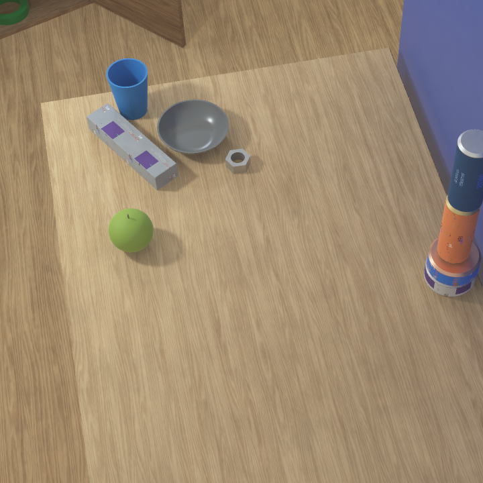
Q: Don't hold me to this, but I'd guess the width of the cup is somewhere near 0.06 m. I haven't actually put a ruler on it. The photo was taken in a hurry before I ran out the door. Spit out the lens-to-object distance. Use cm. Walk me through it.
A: Actual span ≈ 6.3 cm
Edges: (111, 89), (147, 89)
Span in the image = 147 - 111 = 36 px
Focal length ≈ 1100 px
Depth = focal length × actual span / span in the image = 1100 × 6.3 / 36 = 192.5 cm
